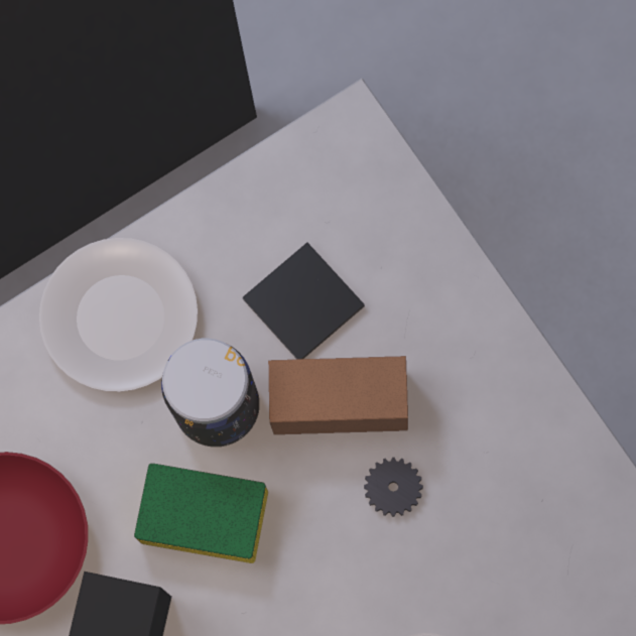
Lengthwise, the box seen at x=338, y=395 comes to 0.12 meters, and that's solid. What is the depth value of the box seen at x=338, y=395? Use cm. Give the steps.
Actual size = 12.0 cm (from the question)
Edge pixels: (269, 397), (406, 393)
Size in pixels = √((406 − 269)² + (397 − 393)²) = 137 px
Focal length ≈ 1840 px
Distance from the camera = focal length × actual size ÷ size in pixels = 1840 × 12.0 ÷ 137 = 161.2 cm
